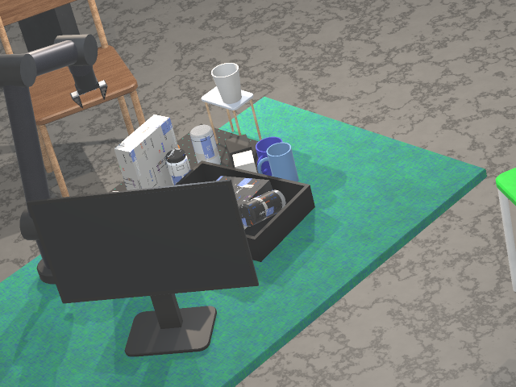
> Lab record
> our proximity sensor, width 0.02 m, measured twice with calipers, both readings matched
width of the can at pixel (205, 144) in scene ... 0.07 m
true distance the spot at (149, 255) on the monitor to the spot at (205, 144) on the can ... 0.75 m
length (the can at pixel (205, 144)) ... 0.11 m
